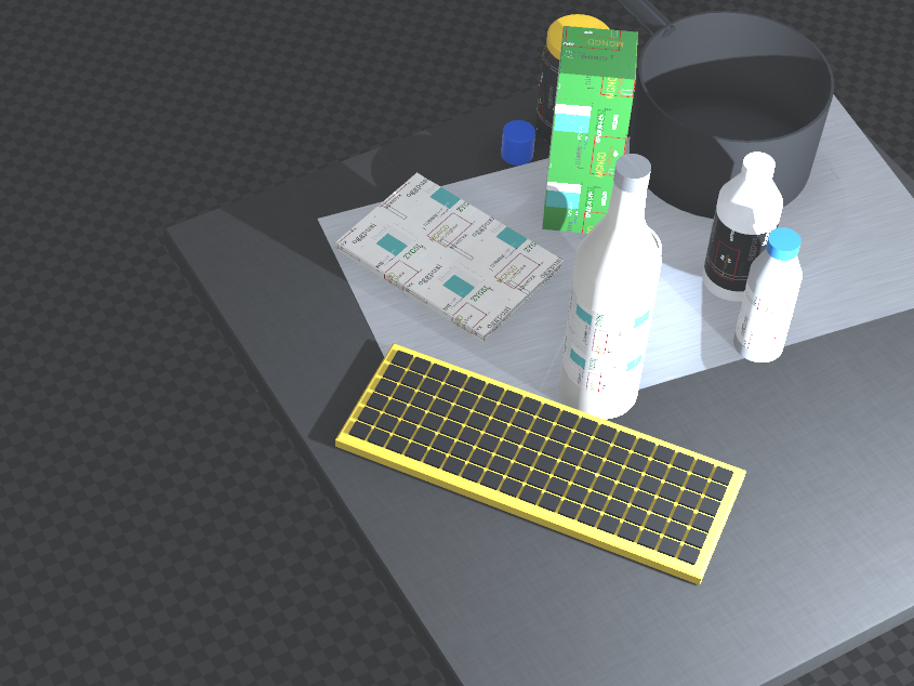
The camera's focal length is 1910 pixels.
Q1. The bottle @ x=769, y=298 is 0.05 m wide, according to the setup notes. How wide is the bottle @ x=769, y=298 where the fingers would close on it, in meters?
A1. 0.05

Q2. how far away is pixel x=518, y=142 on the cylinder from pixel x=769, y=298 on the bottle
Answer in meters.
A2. 0.37

